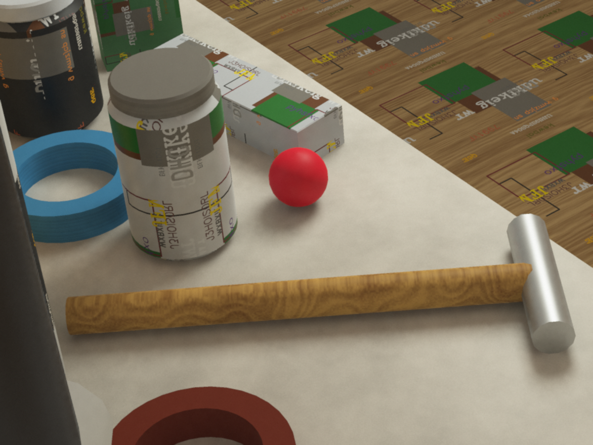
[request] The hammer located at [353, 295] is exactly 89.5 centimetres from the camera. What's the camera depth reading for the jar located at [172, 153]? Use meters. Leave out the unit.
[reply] 0.911
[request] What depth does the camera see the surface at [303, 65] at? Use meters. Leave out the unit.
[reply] 2.472
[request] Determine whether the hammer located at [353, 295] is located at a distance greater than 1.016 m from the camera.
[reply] no
